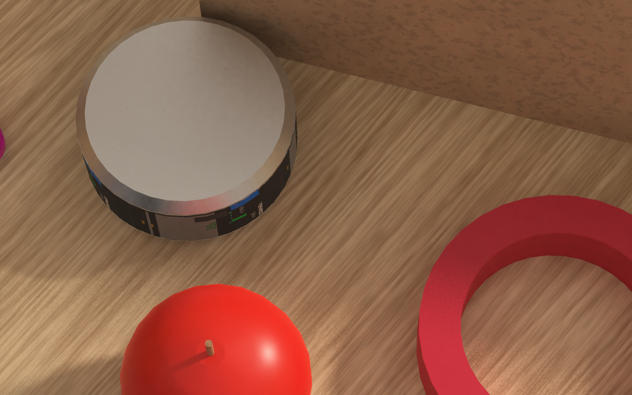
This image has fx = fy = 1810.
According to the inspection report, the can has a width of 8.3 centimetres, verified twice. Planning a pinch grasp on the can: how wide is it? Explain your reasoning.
Physical size = 8.3 cm (your figure)
Answer: 8.3 cm
